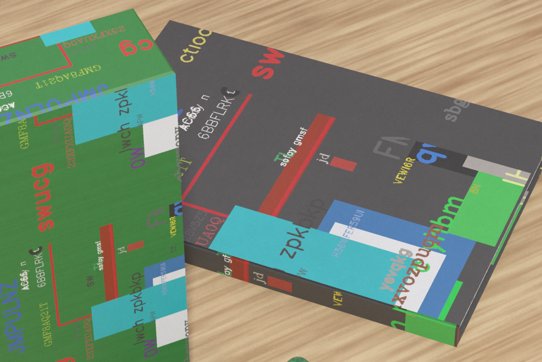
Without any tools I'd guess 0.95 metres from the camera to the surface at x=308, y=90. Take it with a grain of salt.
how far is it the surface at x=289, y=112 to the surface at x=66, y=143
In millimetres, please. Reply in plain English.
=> 235 mm
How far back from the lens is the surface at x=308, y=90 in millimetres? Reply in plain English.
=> Close to 880 mm.
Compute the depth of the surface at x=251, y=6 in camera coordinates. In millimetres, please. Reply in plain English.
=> Close to 939 mm.
